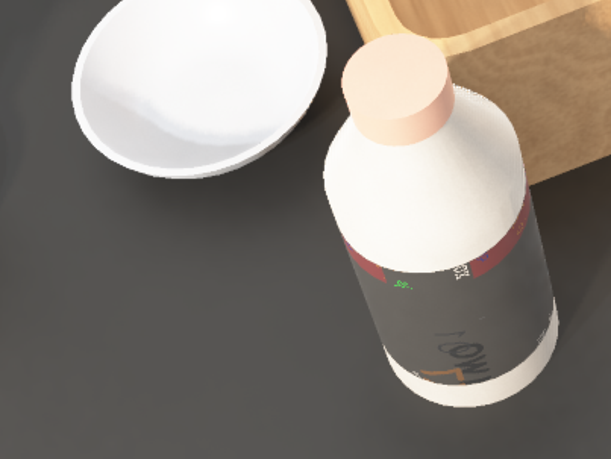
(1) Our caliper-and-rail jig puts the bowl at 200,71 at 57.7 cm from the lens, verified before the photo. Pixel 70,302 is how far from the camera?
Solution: About 54.7 cm.
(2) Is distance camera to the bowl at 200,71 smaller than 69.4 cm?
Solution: Yes.
